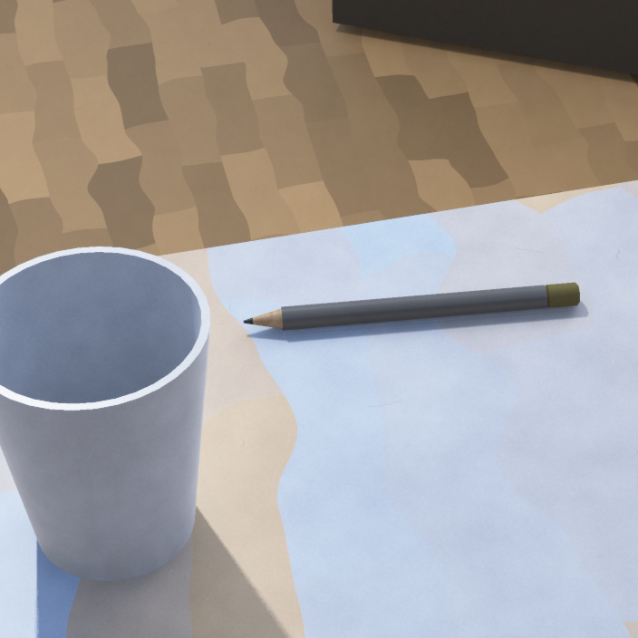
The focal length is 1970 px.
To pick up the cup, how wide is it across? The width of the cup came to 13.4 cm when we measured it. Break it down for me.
Actual size = 13.4 cm (as stated)
No estimate is needed, so the answer is 13.4 cm.
